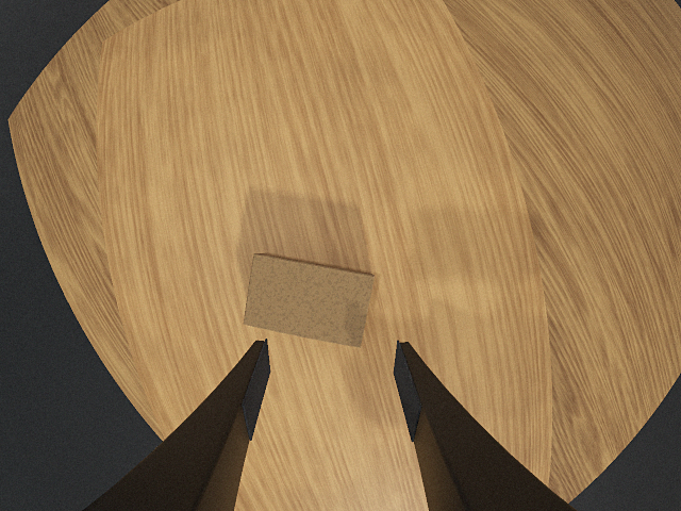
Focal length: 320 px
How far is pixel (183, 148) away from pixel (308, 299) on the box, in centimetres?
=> Approximately 17.3 cm.
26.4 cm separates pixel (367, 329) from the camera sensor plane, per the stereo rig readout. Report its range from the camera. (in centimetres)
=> 26.4 cm.
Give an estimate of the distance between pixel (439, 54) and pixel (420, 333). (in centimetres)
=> Approximately 26.9 cm.
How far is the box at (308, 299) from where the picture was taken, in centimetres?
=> Approximately 23.9 cm.
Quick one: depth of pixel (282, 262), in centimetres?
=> Approximately 23.9 cm.
